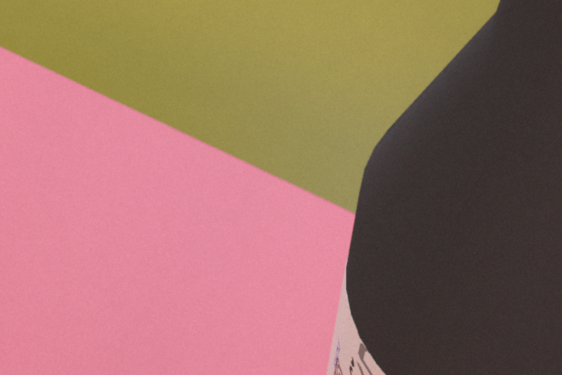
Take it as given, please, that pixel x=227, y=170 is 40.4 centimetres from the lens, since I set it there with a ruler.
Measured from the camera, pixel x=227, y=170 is 40.4 centimetres away.
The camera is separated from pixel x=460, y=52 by 18.6 centimetres.
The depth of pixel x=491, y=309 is 18.2 centimetres.
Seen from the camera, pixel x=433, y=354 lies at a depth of 19.5 centimetres.
